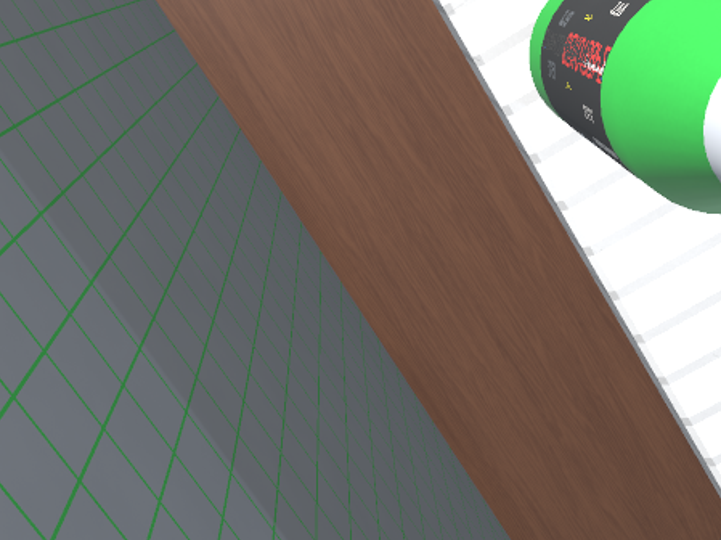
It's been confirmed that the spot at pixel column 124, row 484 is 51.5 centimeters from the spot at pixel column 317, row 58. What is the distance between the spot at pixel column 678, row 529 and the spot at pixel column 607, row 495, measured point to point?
approximately 7.6 centimeters
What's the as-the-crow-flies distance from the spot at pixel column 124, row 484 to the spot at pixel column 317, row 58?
51.5 centimeters
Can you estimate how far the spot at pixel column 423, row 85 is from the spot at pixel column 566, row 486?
approximately 38.3 centimeters
